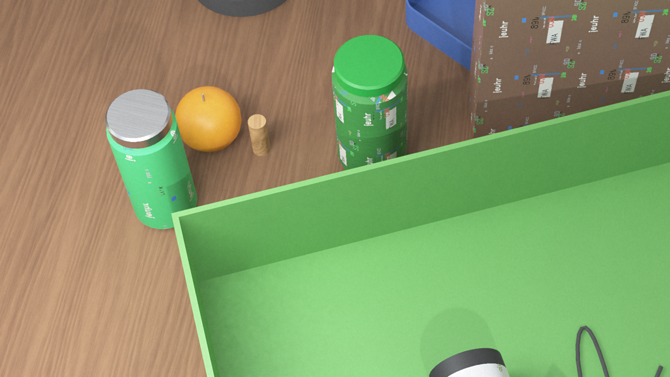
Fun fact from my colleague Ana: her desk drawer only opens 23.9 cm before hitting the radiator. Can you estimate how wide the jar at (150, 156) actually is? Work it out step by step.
Distance ≈ 105.2 cm
Edge pixels: (118, 167), (184, 150)
Span in the image = √((184 − 118)² + (167 − 150)²) = 68 px
Focal length ≈ 1150 px
True span = distance × span in the image / focal length = 105.2 × 68 / 1150 = 6.2 cm
